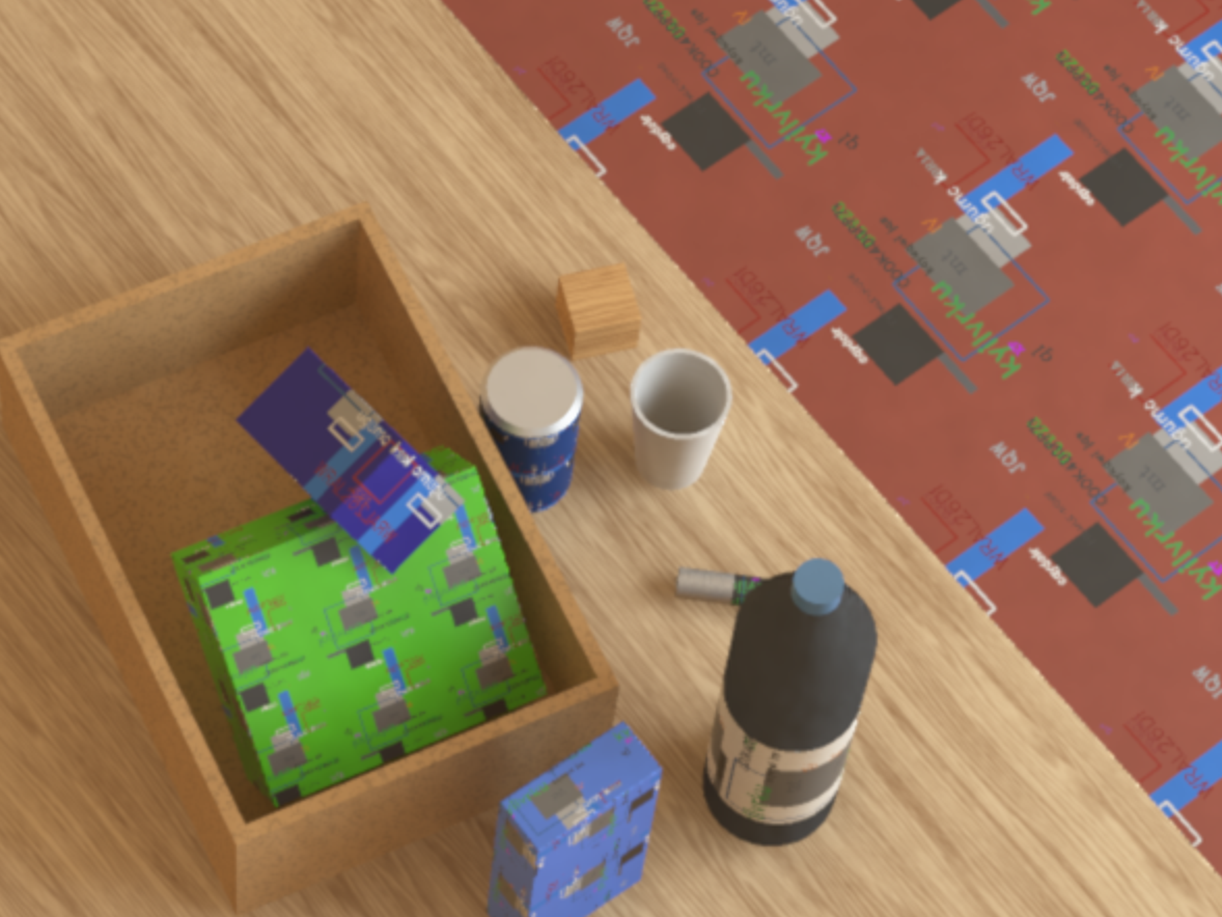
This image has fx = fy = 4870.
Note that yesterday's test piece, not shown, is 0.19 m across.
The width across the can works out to 0.06 m.
